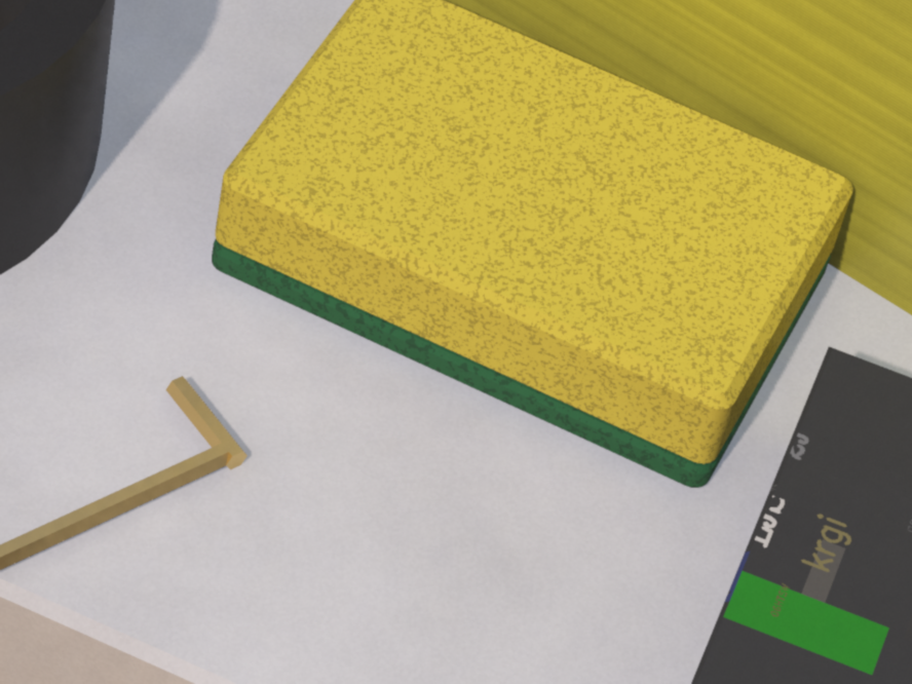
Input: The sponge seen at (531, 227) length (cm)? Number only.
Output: 10.1
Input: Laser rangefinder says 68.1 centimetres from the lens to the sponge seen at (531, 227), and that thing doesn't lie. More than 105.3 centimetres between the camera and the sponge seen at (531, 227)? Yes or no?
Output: No
